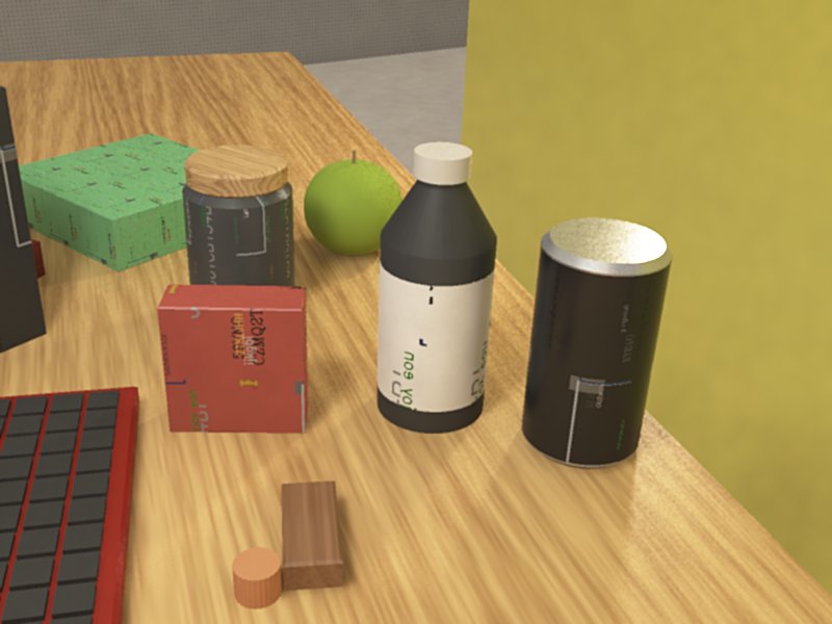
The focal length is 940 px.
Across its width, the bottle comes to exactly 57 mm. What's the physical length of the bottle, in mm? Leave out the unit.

152

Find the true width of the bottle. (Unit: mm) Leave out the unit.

57

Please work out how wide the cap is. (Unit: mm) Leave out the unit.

20

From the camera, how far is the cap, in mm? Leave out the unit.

378

